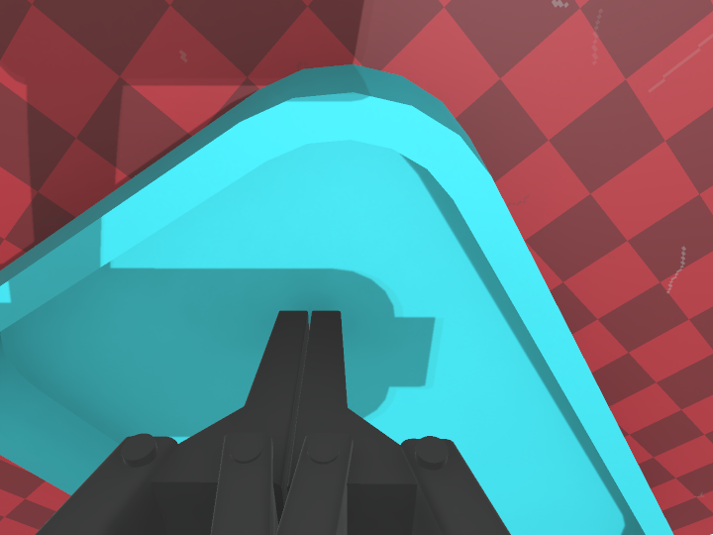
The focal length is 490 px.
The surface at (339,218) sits 94 millimeters from the camera.
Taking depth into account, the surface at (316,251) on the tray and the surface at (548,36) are 55 millimeters apart.
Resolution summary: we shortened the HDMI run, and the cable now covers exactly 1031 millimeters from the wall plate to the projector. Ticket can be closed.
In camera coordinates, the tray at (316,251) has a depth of 98 millimeters.
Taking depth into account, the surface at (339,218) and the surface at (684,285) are 78 millimeters apart.
